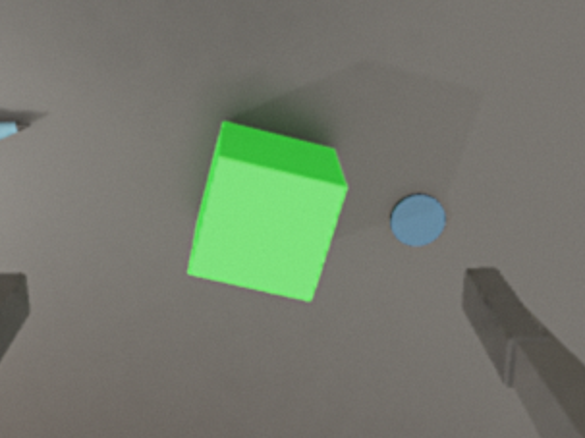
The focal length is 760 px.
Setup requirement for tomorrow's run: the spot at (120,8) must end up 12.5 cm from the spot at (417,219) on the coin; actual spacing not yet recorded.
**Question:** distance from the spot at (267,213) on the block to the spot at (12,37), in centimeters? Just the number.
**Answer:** 10

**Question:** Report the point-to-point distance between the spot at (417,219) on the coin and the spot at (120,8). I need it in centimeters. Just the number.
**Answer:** 12.2

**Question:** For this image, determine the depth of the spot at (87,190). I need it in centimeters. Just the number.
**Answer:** 26

